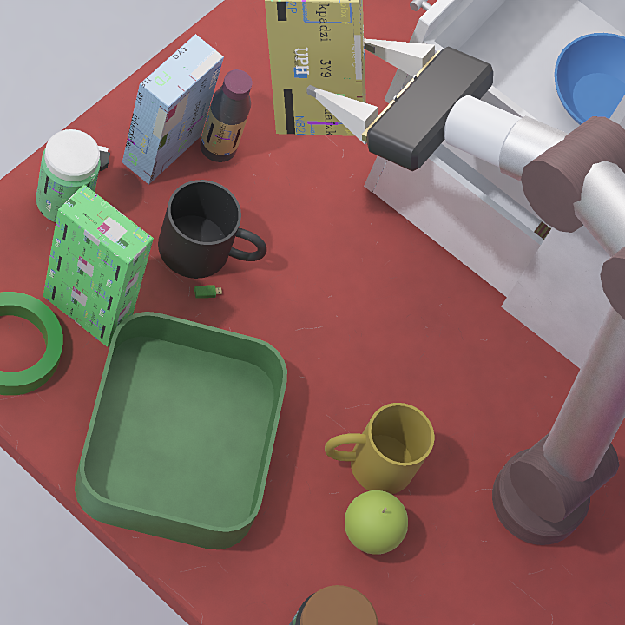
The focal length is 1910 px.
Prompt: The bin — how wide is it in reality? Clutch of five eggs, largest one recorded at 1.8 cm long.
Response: 19 cm

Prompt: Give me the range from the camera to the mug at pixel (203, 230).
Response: 207 cm

